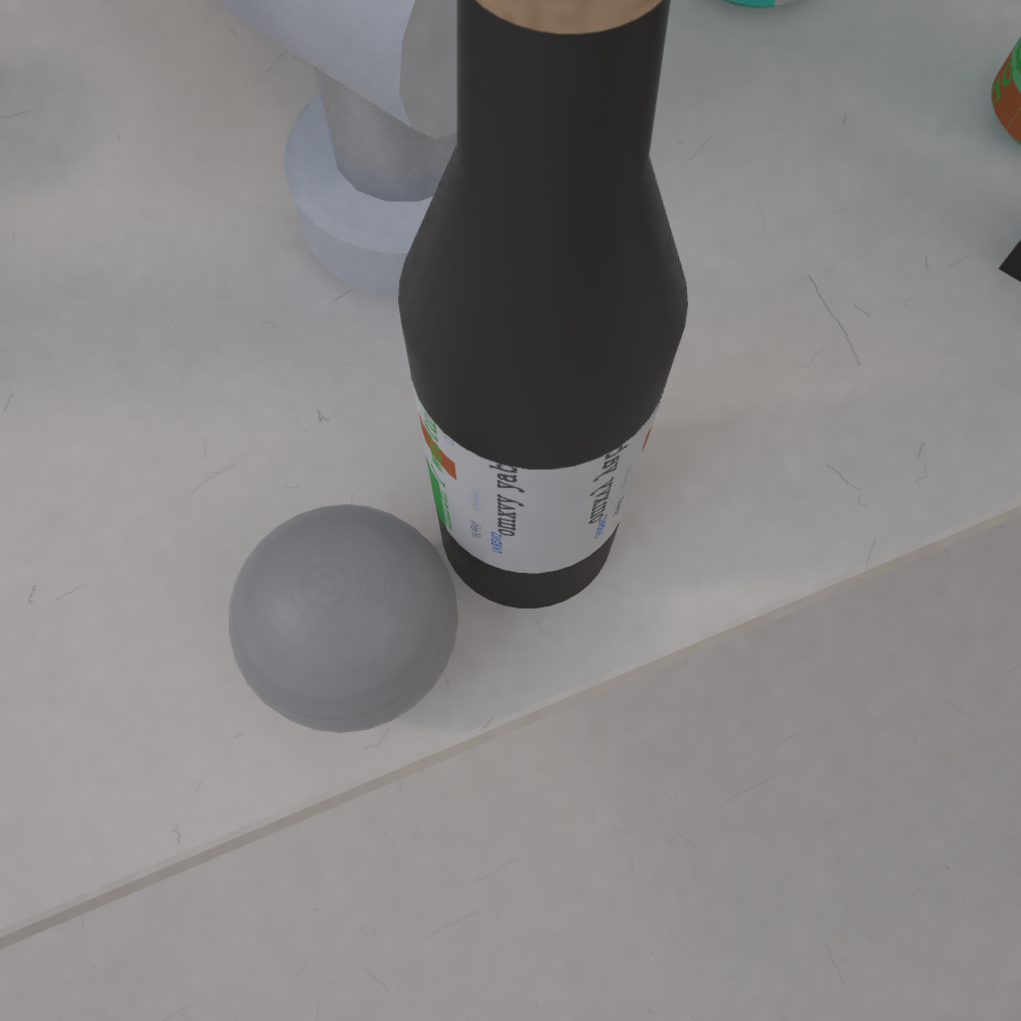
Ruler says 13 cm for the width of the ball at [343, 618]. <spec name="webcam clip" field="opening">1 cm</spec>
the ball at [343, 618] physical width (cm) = 13
